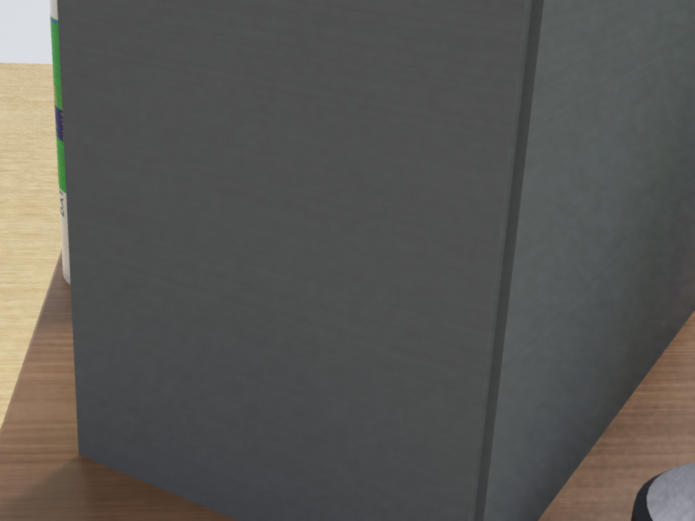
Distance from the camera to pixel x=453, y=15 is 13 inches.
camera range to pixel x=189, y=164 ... 15.8 inches
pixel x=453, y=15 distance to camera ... 13 inches
